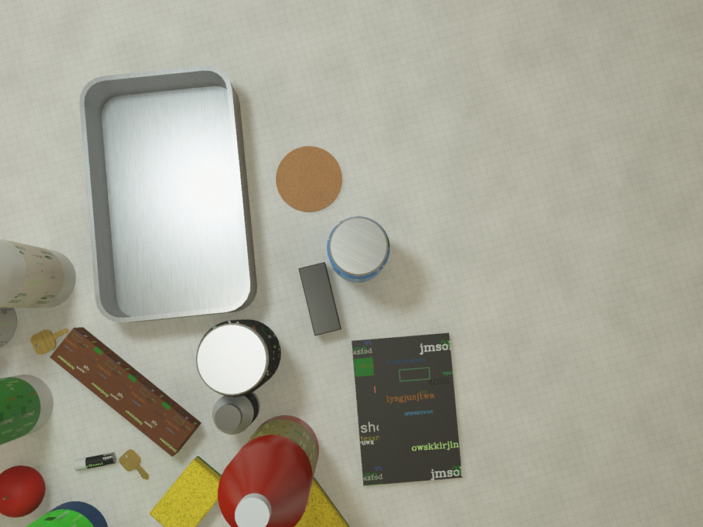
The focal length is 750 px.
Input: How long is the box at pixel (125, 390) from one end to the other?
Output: Maybe 19.8 centimeters.
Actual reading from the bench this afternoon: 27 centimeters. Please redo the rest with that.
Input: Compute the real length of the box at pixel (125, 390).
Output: 27 centimeters.
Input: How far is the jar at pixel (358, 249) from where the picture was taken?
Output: 115.5 centimeters.
